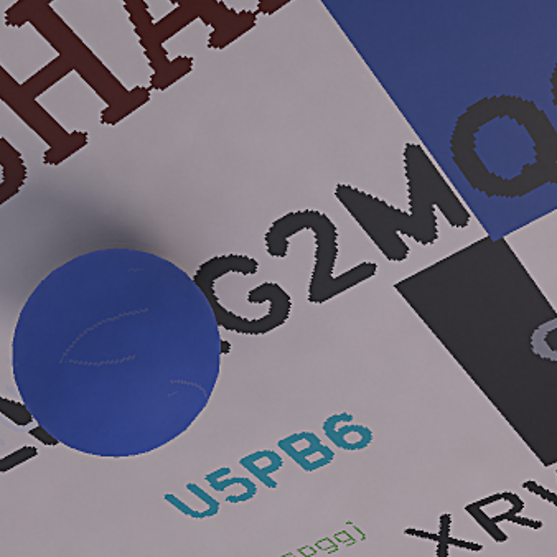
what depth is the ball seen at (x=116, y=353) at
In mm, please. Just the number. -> 143
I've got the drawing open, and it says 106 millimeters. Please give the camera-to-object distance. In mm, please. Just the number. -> 106
